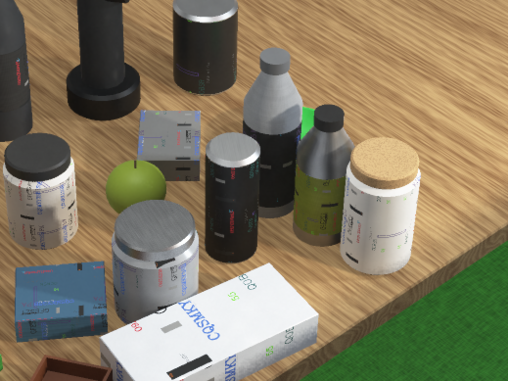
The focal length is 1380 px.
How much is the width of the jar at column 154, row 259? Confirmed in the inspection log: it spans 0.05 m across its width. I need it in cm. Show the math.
Real span = 5.0 cm, as given
Answer: 5.0 cm
